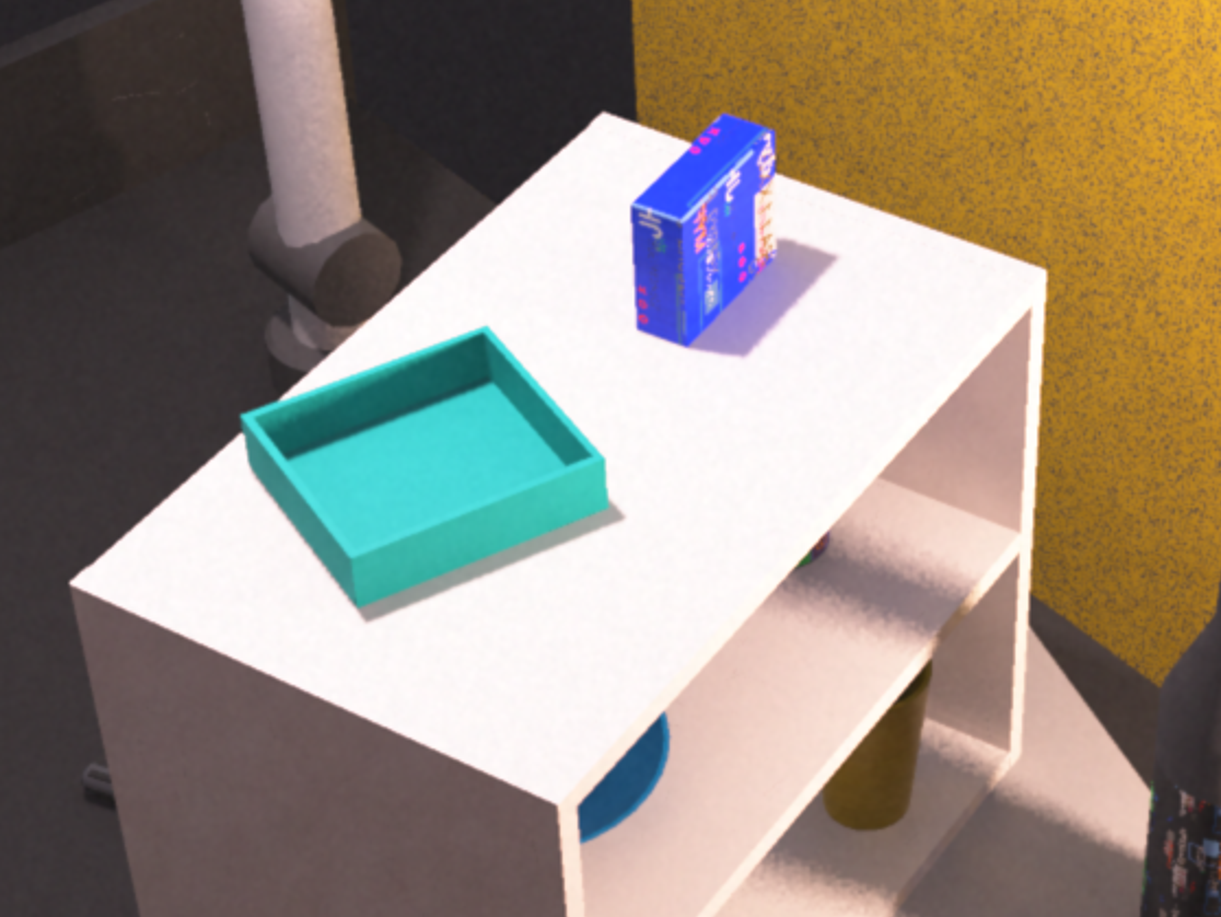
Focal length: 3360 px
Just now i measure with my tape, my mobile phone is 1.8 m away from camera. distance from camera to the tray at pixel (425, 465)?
about 1.52 m
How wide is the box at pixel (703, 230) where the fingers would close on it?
about 0.09 m
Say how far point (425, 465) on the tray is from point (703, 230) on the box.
about 0.17 m
